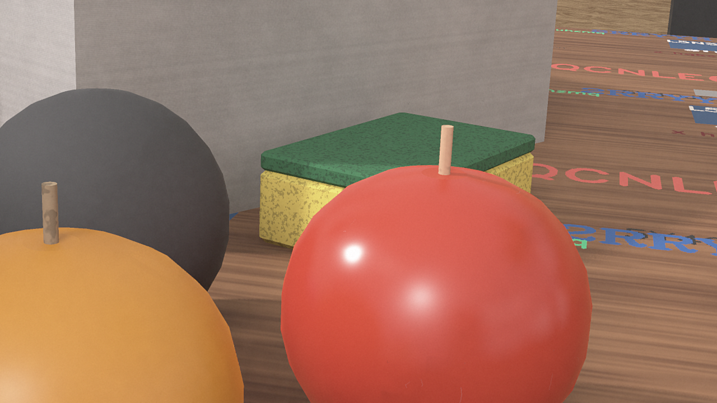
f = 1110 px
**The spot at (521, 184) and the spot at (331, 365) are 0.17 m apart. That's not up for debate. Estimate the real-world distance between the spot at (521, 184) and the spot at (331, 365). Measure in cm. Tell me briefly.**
The straight-line distance between the spot at (521, 184) and the spot at (331, 365) is 17 centimeters.

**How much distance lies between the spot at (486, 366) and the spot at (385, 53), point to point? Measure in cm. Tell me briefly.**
Measured in 3D, the distance from the spot at (486, 366) to the spot at (385, 53) is 21.1 centimeters.

